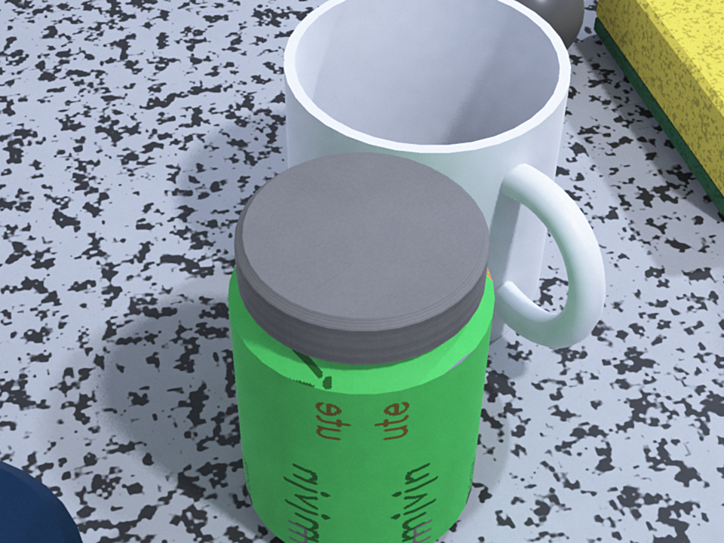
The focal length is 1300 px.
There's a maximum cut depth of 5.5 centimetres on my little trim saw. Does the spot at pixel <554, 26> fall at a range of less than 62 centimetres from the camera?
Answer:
yes
